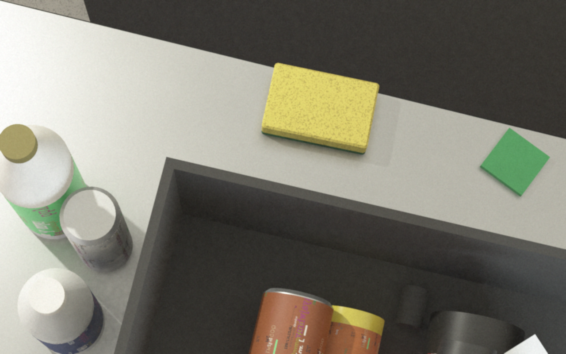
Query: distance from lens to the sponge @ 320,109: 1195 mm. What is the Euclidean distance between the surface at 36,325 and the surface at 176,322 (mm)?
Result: ~165 mm.
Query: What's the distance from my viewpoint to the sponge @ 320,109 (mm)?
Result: 1195 mm.
